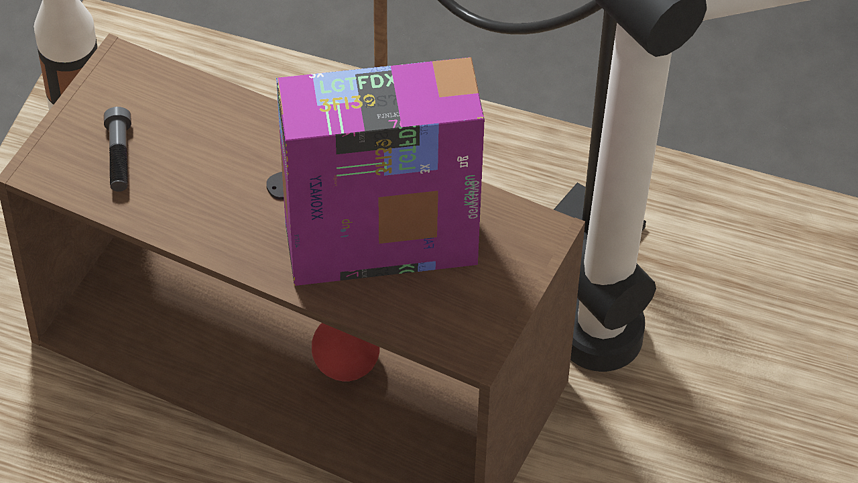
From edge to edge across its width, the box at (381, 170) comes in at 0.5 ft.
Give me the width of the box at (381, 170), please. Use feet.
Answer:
0.5 ft.
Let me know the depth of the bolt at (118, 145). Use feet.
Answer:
6.4 ft.
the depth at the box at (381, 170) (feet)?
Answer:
5.8 ft.
